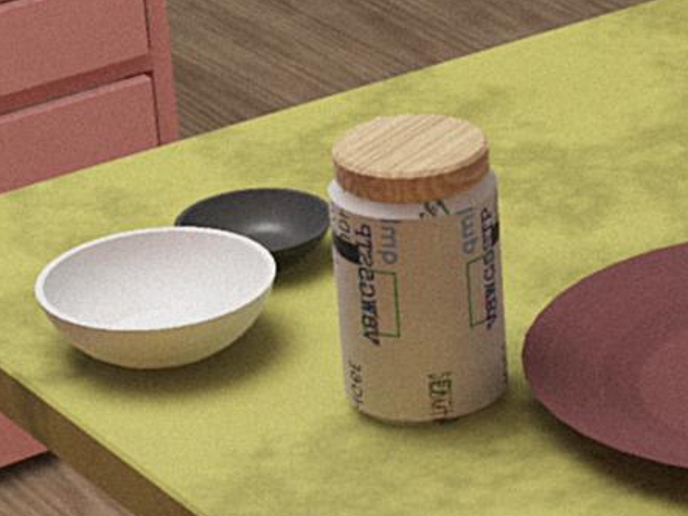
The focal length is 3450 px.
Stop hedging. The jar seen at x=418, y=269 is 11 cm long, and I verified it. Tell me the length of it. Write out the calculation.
Real size ≈ 11.0 cm (your figure)
So the length is 11.0 cm.
